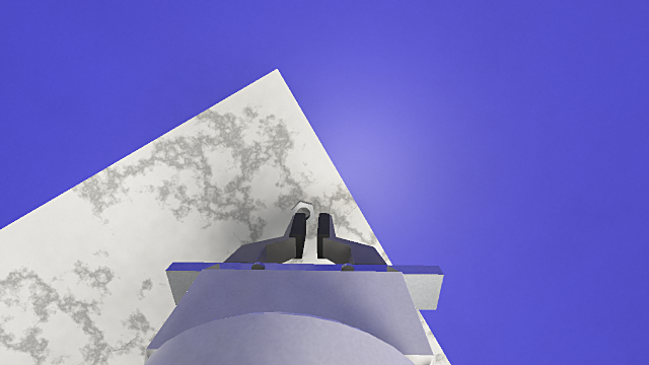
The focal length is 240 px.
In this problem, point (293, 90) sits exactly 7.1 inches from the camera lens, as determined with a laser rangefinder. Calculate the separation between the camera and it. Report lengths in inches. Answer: 7.1 inches
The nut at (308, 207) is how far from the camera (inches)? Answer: approx. 7.1 inches
